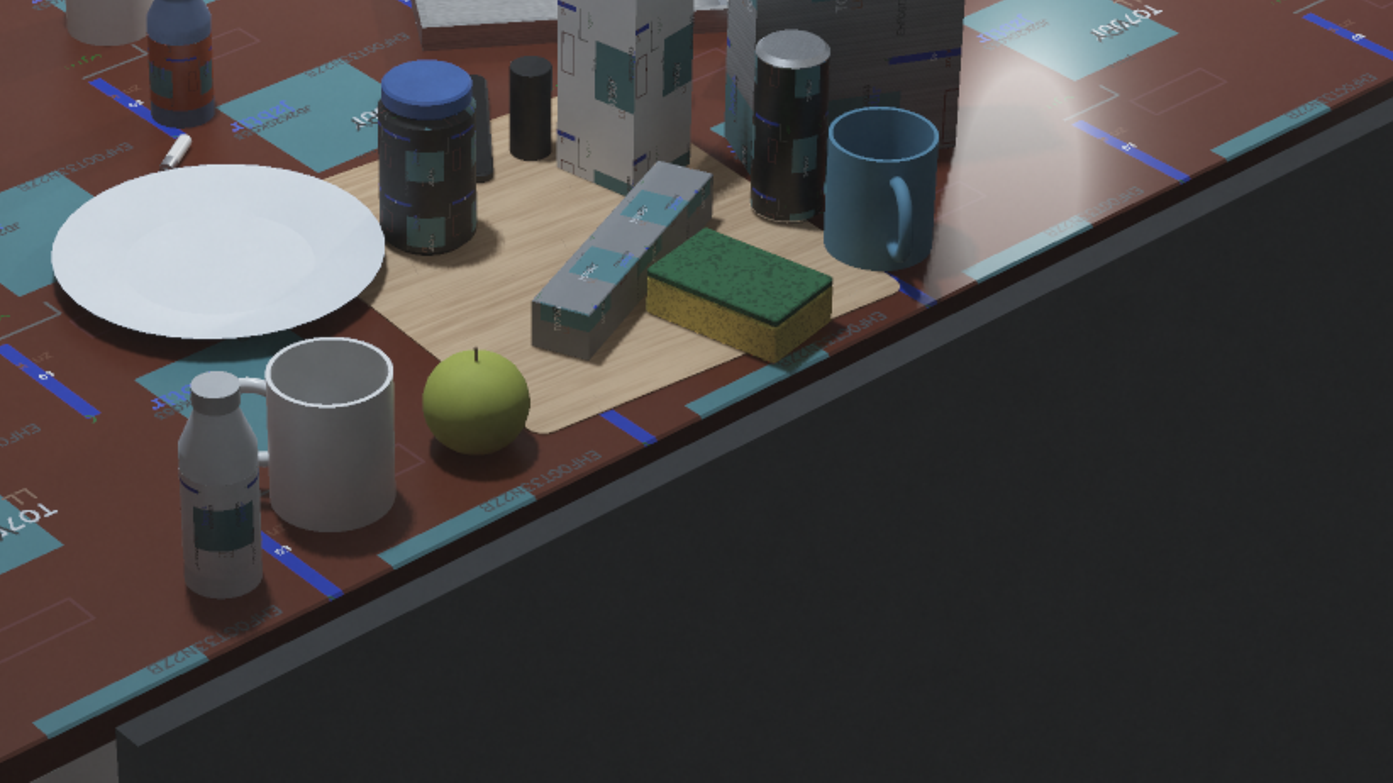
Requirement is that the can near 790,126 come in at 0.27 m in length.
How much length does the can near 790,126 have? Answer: around 0.14 m
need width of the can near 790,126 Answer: around 0.05 m
